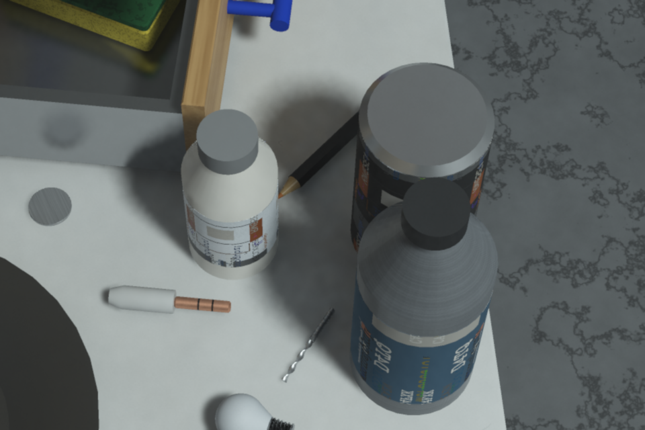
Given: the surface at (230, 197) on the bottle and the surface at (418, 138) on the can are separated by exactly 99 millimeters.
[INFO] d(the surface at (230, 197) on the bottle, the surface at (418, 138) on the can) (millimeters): 99
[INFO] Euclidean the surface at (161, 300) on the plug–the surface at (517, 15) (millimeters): 1015
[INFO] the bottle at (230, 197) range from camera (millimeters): 793
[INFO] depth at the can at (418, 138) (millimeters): 765
